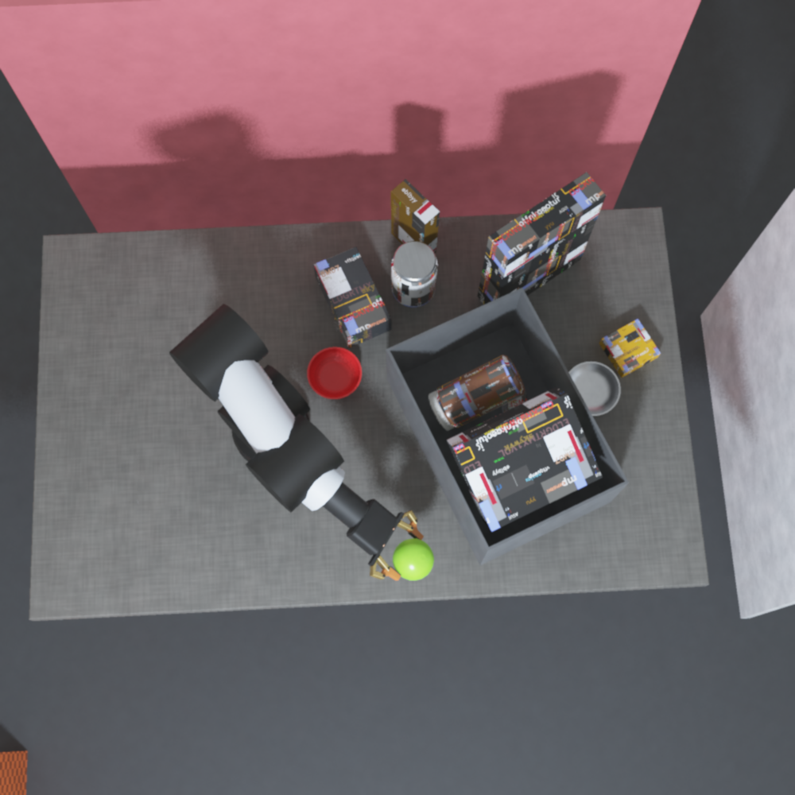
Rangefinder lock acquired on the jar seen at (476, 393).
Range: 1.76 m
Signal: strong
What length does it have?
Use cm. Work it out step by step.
Distance: about 176.0 cm (your figure)
Opposite edges: (435, 413), (517, 372)
Apparent size = sqrt((517 - 435)^2 + (413 - 372)^2) = 92 px
Focal length: about 1150 px
True size = distance * apparent size / focal length = 176.0 * 92 / 1150 = 14.1 cm
